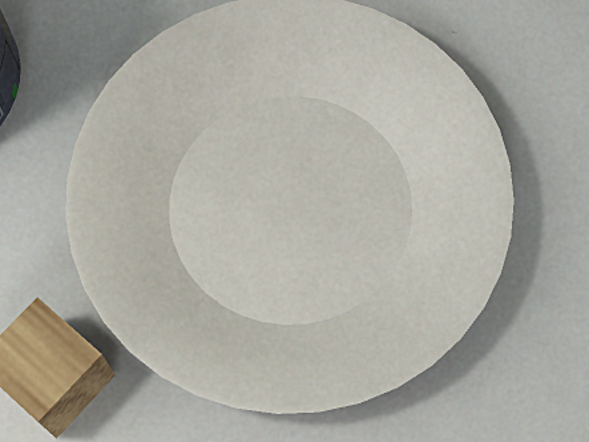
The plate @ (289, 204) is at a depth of 46.1 cm.
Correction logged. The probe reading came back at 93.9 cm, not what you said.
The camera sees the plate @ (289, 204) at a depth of 93.9 cm.
